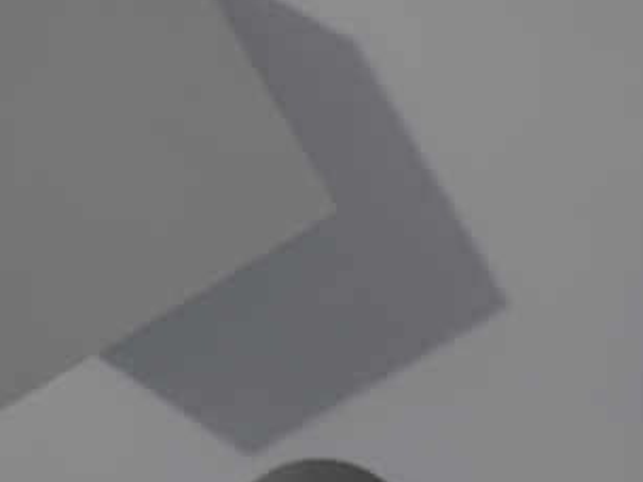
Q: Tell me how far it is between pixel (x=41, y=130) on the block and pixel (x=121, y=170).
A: Roughly 0.009 meters.
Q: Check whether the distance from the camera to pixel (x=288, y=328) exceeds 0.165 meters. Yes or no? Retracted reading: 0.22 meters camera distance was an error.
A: no
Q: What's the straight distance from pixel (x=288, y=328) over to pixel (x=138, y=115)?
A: It's about 0.052 meters.
